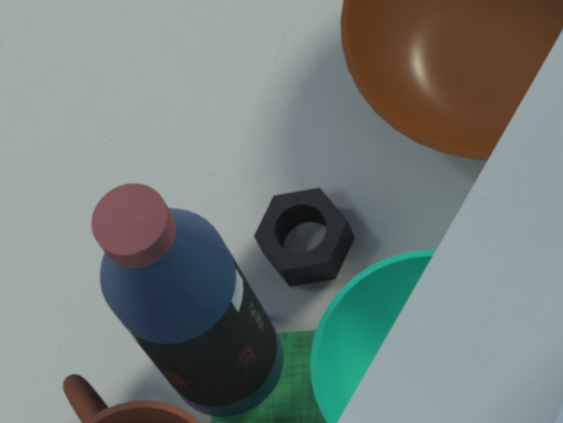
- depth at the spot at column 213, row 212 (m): 0.844
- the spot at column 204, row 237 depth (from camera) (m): 0.699
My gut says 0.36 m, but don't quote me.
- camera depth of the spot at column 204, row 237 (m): 0.699
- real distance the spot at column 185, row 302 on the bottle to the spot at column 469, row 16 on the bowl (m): 0.246
